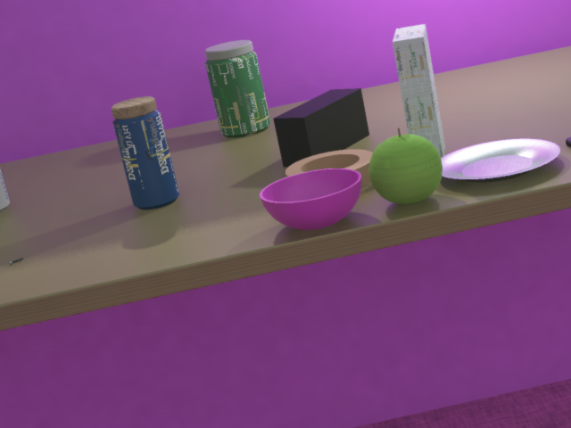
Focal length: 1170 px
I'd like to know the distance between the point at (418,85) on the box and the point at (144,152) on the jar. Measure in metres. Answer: The Euclidean distance from the point at (418,85) on the box to the point at (144,152) on the jar measures 0.36 m.
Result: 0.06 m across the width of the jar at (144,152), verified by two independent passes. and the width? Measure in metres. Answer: The true width of the jar at (144,152) is 0.06 m.
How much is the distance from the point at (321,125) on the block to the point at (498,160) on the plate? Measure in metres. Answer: Measured point to point, the point at (321,125) on the block and the point at (498,160) on the plate are 0.27 m apart.
